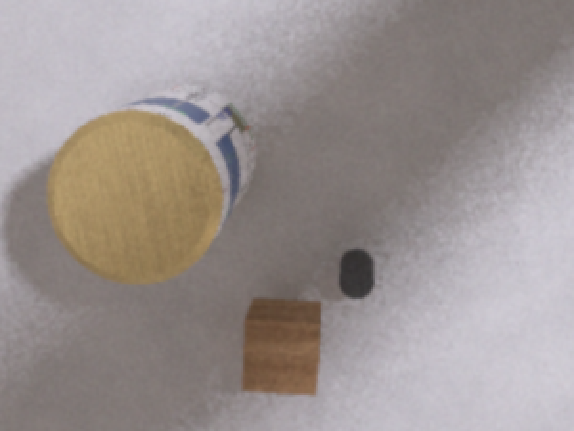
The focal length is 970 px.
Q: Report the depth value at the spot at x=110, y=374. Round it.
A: ~50 cm.
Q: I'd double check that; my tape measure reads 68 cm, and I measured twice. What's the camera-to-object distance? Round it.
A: 68 cm.
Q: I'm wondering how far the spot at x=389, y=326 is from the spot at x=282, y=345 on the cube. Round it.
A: ~8 cm.
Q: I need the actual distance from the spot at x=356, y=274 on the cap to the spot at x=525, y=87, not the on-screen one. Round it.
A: ~16 cm.
